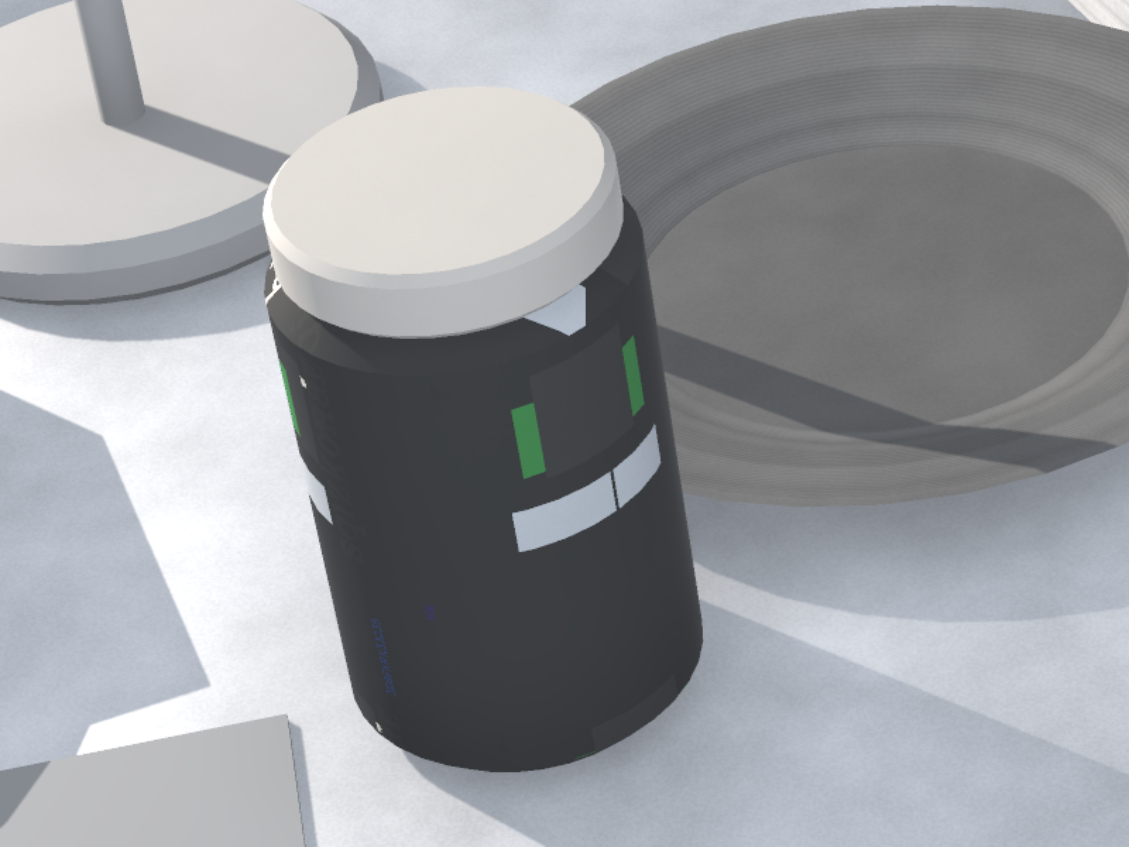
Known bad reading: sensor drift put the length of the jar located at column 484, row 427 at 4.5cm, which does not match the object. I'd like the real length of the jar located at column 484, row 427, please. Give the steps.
Depth ≈ 80.9 cm
Edge pixels: (417, 93), (561, 764)
Size in the image = √((561 - 417)² + (764 - 93)²) = 686 px
Focal length ≈ 3980 px
Physical size = depth · size in the image / focal length = 80.9 · 686 / 3980 = 13.9 cm
